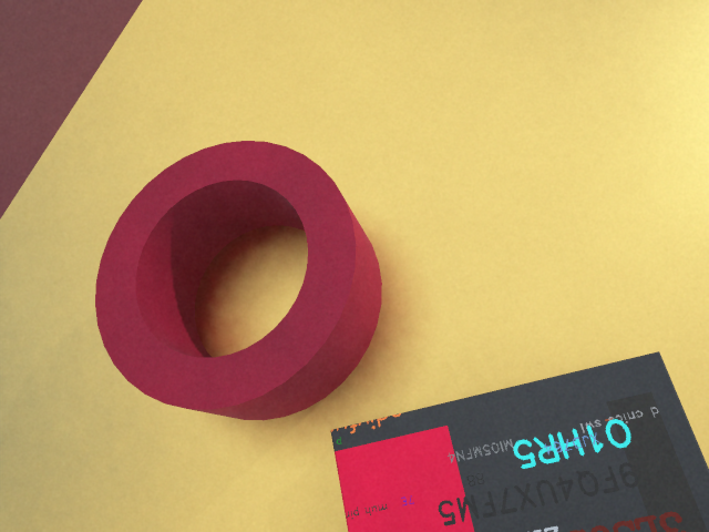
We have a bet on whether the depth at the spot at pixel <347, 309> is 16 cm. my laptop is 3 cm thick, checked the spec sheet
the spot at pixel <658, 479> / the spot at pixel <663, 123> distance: 15 cm
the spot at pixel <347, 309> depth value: 21 cm
